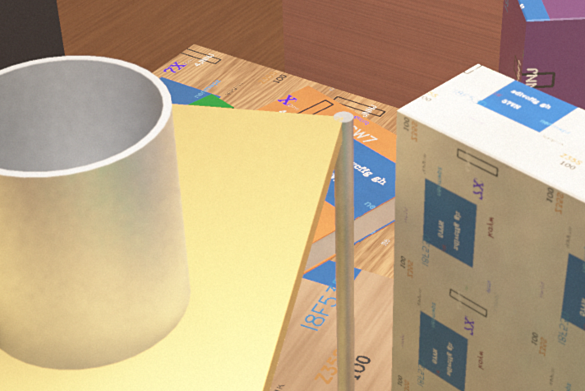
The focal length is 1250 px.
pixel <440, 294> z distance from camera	0.557 m.
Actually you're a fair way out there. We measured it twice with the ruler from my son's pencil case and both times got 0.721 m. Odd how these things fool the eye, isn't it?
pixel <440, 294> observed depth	0.721 m.
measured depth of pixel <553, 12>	1.002 m.
